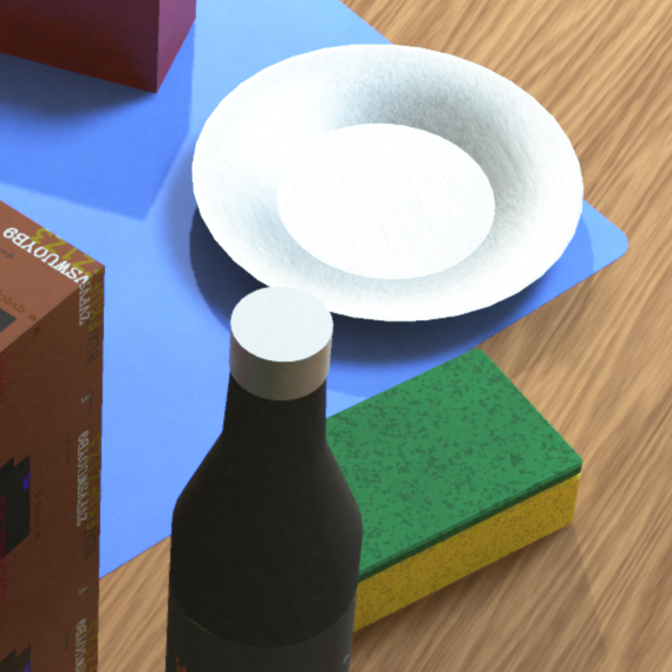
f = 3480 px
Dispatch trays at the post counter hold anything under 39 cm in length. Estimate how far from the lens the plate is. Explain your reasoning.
True size ≈ 15.3 cm
Endpoints: (194, 183), (581, 183)
Size in the image = 581 − 194 = 387 px
Depth = focal length × true size / size in the image = 3480 × 15.3 / 387 = 137.6 cm
